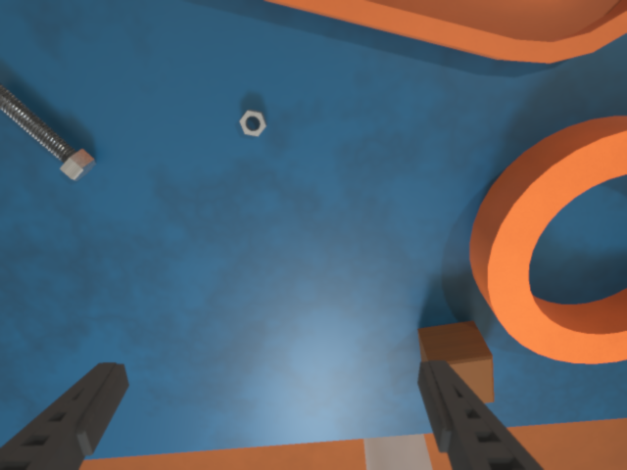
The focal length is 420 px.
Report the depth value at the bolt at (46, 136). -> 6.8 inches
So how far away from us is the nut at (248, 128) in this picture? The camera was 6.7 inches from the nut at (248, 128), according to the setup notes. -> 6.7 inches
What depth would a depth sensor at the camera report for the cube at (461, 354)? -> 7.5 inches
